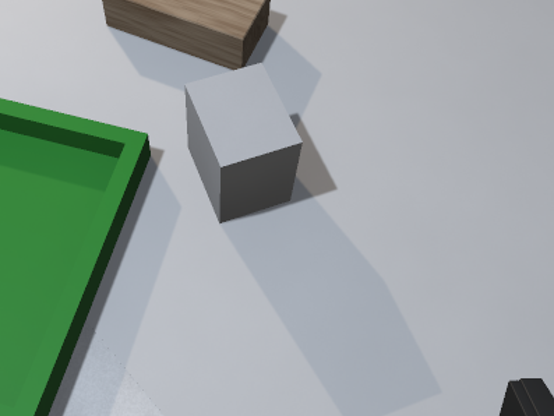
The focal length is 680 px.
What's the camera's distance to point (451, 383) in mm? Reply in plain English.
In camera coordinates, point (451, 383) has a depth of 242 millimeters.
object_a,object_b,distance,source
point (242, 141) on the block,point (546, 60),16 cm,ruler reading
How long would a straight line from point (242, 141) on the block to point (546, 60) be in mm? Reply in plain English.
From point (242, 141) on the block to point (546, 60) it is 160 millimeters.
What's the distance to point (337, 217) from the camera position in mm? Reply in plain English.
Point (337, 217) is at a depth of 261 millimeters.
